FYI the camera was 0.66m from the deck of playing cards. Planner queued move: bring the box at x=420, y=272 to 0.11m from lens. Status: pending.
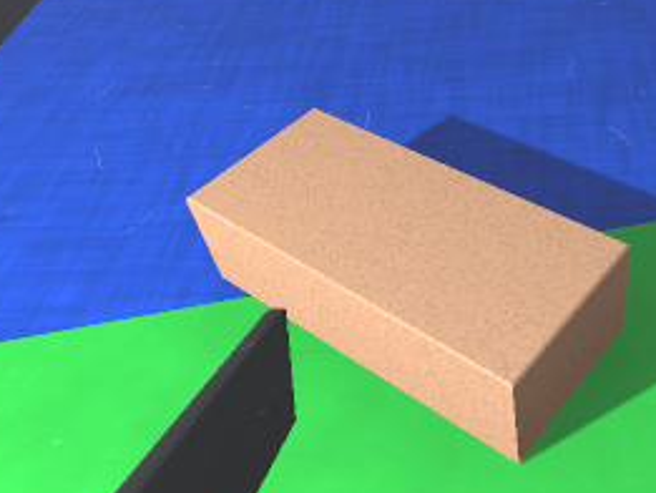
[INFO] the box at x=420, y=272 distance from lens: 0.21m
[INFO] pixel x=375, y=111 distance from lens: 0.34m
